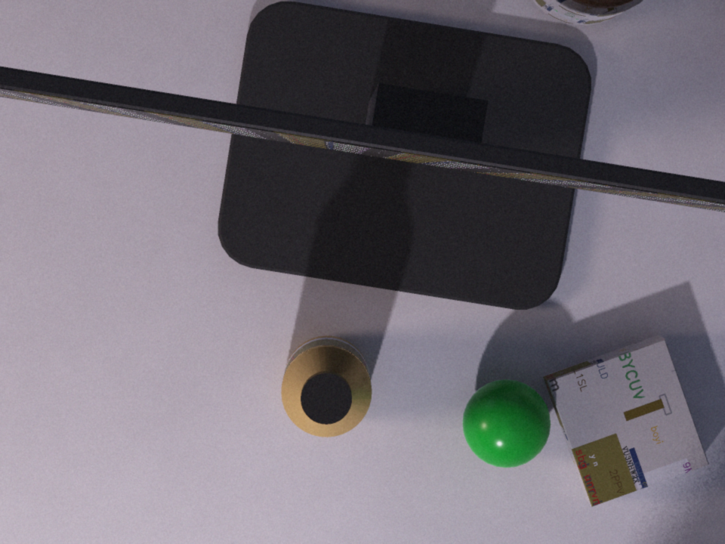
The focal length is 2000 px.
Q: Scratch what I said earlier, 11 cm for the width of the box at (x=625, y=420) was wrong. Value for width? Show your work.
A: Depth ≈ 125.1 cm
Edges: (565, 441), (686, 399)
Size in the image = √((686 − 565)² + (441 − 399)²) = 128 px
Physical size = depth × size in the image ÷ focal length = 125.1 × 128 ÷ 2000 = 8.0 cm
